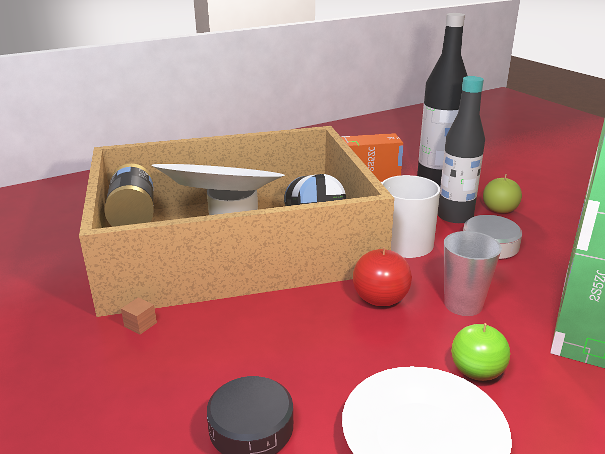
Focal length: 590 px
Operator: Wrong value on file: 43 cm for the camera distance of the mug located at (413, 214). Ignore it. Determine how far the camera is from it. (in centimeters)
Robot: It's 84.6 cm away.
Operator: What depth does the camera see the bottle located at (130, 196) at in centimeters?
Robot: Depth: 79 cm.
